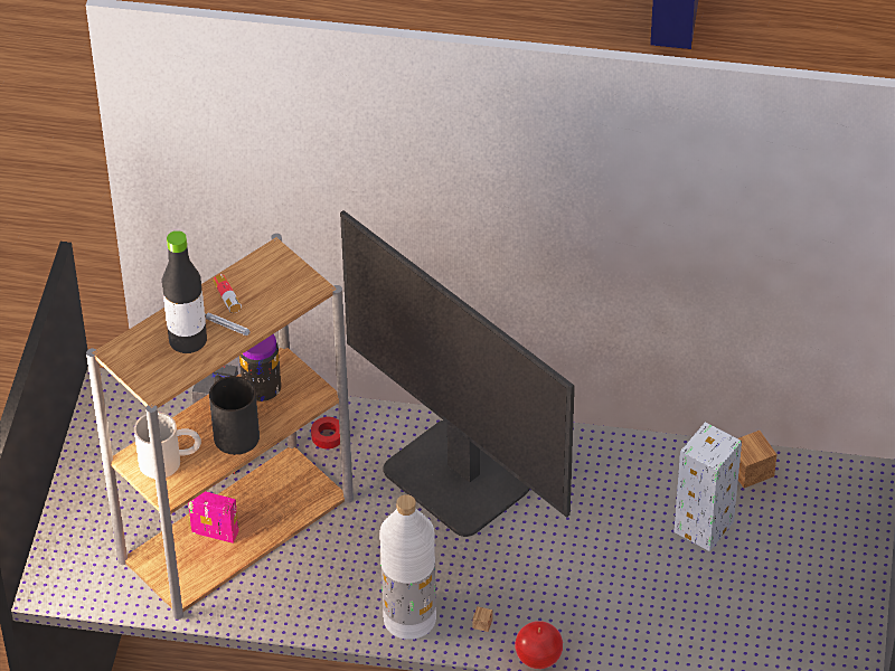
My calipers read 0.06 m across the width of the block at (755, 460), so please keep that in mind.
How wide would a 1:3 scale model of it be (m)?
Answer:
0.02 m
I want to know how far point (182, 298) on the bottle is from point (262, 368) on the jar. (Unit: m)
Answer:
~0.34 m
